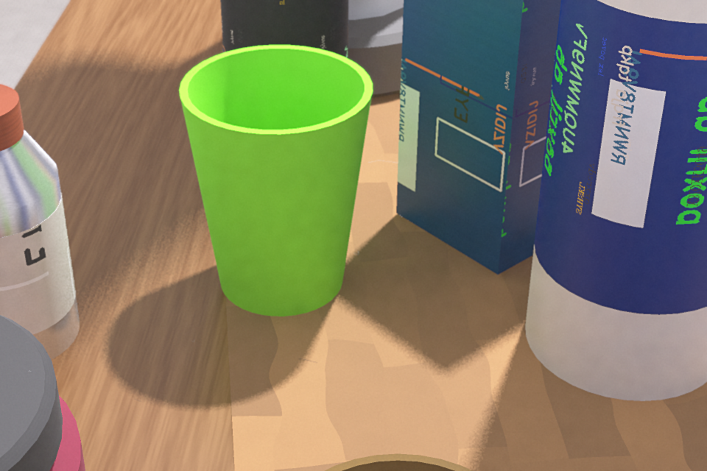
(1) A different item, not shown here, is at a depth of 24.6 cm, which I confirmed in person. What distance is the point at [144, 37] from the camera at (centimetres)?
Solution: The depth of the point at [144, 37] is 71.1 cm.
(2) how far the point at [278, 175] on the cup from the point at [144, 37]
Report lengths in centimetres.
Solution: The vector from the point at [278, 175] on the cup to the point at [144, 37] has a length of 29.2 cm.
